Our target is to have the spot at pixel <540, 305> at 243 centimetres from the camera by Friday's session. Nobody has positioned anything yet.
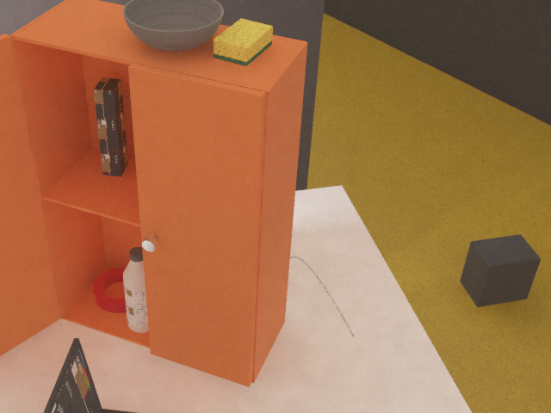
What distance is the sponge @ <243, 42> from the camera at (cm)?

Maybe 110 centimetres.

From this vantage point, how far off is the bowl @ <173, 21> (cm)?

Estimated at 120 centimetres.

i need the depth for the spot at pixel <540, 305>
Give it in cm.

282 centimetres, roughly.

